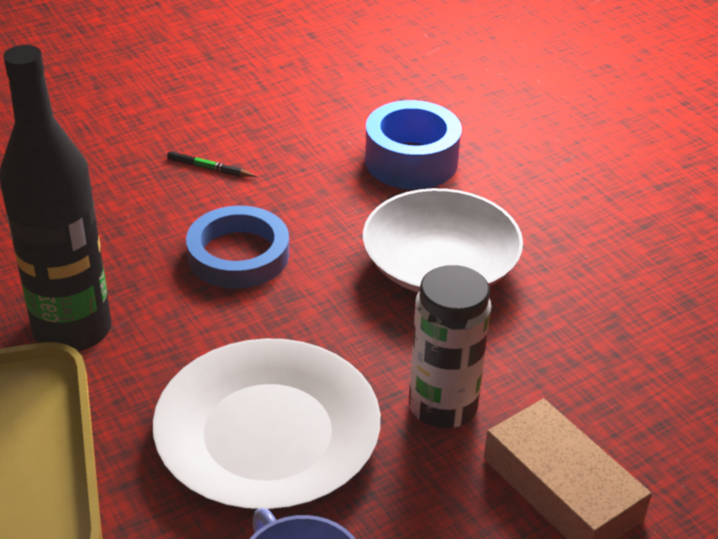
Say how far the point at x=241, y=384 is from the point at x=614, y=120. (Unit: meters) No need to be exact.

The direct distance between the point at x=241, y=384 and the point at x=614, y=120 works out to 0.62 m.

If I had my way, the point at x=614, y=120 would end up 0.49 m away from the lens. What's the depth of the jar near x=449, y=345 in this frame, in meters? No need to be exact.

Measured from the camera, the jar near x=449, y=345 is 1.01 m away.

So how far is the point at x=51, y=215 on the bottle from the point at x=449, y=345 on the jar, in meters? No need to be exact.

Measured point to point, the point at x=51, y=215 on the bottle and the point at x=449, y=345 on the jar are 0.36 m apart.

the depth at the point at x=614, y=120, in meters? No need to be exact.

The range from the camera to the point at x=614, y=120 is 1.46 m.

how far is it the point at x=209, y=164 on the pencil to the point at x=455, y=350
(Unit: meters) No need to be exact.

The segment joining the point at x=209, y=164 on the pencil and the point at x=455, y=350 has a length of 0.47 m.

